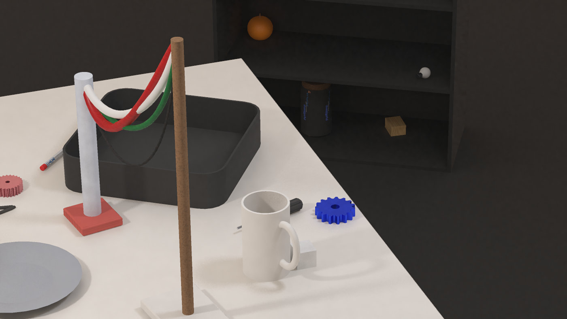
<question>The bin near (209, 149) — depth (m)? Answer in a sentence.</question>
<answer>The depth at the bin near (209, 149) is 2.98 meters.</answer>
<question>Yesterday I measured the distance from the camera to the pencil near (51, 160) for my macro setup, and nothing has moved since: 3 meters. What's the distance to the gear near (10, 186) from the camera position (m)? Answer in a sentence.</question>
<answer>Along the camera's viewing axis, the gear near (10, 186) is 2.91 meters out.</answer>
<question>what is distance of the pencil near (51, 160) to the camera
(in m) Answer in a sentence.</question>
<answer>In camera coordinates, the pencil near (51, 160) has a depth of 3 meters.</answer>
